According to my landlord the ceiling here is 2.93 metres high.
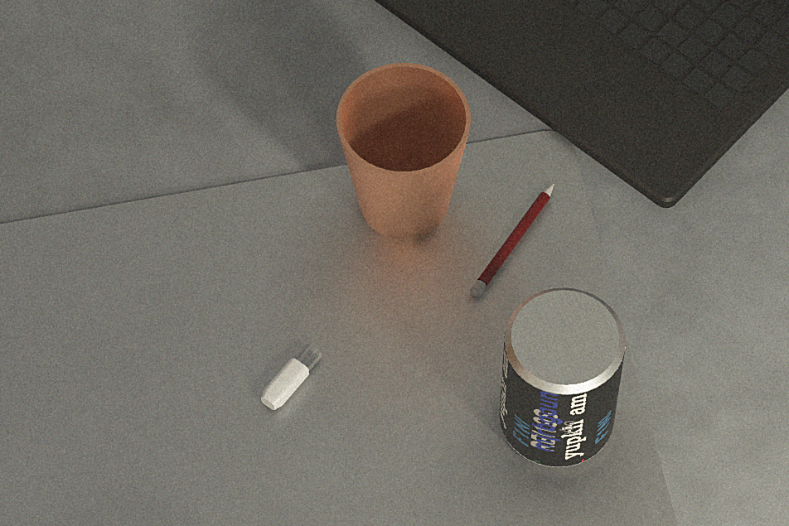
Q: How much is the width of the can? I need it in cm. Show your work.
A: Depth ~ 162.4 cm
Edge pixels: (502, 371), (619, 383)
Span in the image = sqrt((619 - 502)**2 + (383 - 371)**2) = 118 px
Focal length ~ 2650 px
Real span = depth * span in the image / focal length = 162.4 * 118 / 2650 = 7.2 cm
